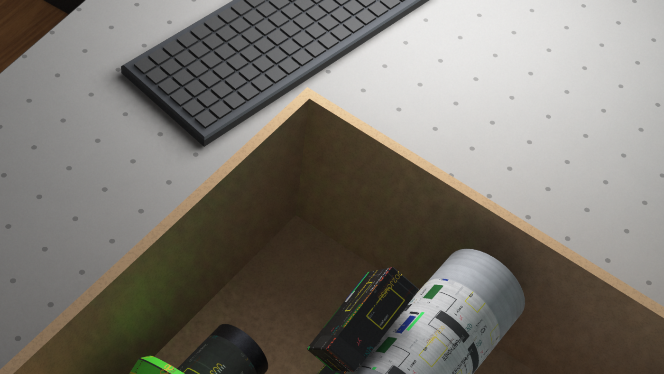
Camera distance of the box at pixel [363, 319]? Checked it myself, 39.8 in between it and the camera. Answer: 39.8 in.
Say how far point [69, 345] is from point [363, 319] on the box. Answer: 8.8 in.
